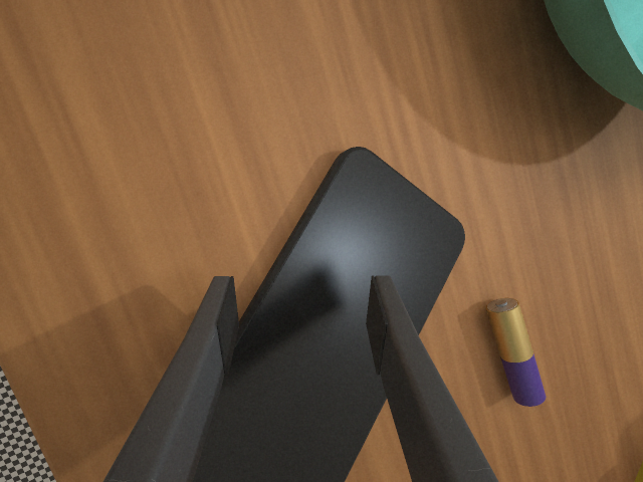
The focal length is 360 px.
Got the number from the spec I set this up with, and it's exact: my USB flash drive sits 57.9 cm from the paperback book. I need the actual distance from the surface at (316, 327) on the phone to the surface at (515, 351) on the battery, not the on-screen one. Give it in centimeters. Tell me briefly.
Looks like 9.6 cm.
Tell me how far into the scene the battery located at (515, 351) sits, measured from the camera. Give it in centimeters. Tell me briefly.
Close to 16.4 cm.
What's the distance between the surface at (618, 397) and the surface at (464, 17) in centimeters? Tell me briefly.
About 22.5 cm.
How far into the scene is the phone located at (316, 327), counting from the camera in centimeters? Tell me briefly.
Looks like 13.4 cm.
